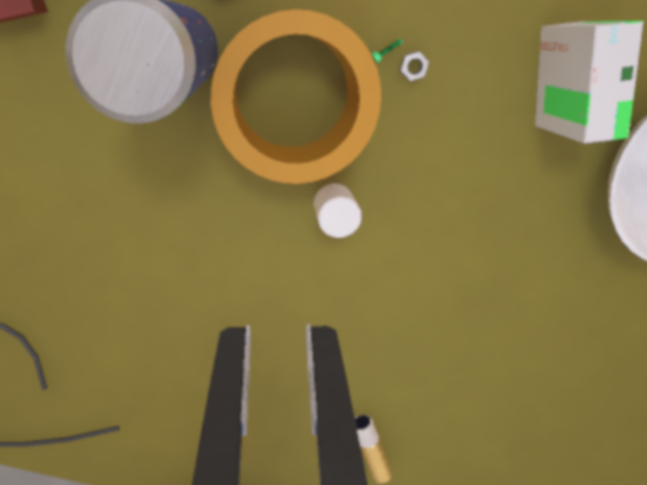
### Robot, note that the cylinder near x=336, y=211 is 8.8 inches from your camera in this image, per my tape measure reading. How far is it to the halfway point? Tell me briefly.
That would be 4.4 inches.

